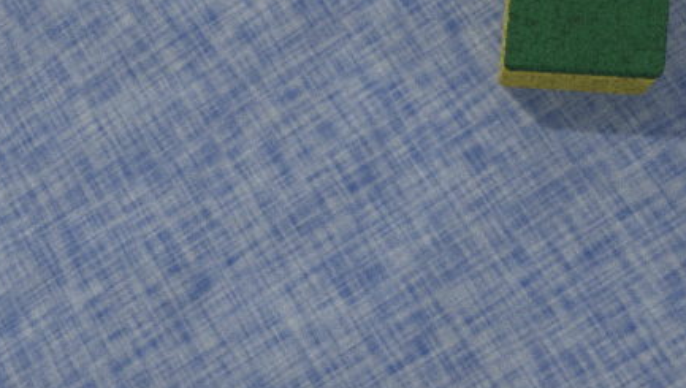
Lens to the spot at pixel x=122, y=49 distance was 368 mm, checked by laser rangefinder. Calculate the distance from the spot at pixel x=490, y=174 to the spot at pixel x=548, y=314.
68 mm
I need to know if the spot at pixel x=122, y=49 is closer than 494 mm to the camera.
Yes
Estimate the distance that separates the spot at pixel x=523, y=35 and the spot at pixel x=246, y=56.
131 mm
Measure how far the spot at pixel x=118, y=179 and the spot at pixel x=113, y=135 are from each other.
23 mm
